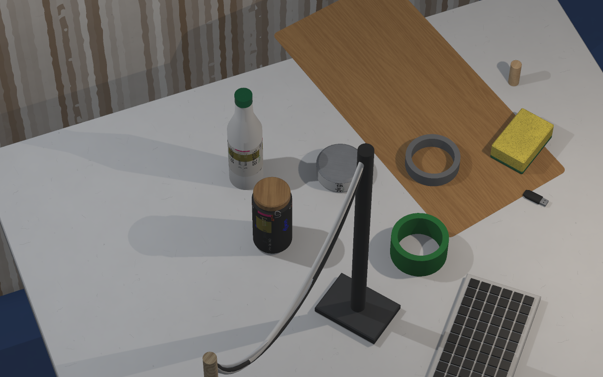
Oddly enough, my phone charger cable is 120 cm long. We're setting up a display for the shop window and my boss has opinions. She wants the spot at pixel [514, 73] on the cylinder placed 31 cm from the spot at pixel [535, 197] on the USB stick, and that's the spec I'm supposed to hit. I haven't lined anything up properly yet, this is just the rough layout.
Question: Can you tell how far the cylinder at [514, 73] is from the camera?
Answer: ~337 cm

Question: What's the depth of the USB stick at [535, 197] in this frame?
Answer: ~325 cm

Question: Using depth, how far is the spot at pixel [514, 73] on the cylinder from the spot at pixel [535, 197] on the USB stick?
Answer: ~26 cm

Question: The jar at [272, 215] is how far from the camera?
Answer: ~309 cm

